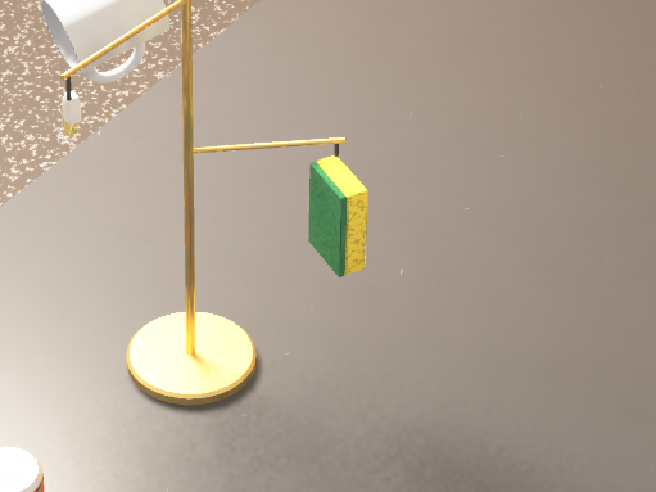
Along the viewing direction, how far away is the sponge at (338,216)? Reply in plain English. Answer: About 2.65 meters.
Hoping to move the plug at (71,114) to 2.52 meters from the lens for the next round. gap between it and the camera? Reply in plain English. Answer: Roughly 2.46 meters from the viewpoint.
